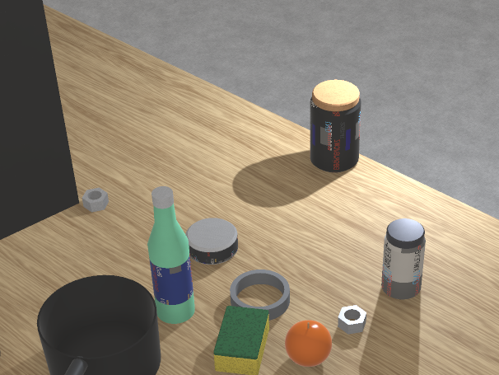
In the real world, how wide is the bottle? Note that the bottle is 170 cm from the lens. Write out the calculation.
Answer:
Depth: about 170.0 cm (given)
Endpoints: (149, 257), (189, 252)
Size in pixels = sqrt((189 - 149)^2 + (257 - 252)^2) = 40 px
Focal length: about 1070 px
Real size = depth * size in pixels / focal length = 170.0 * 40 / 1070 = 6.4 cm
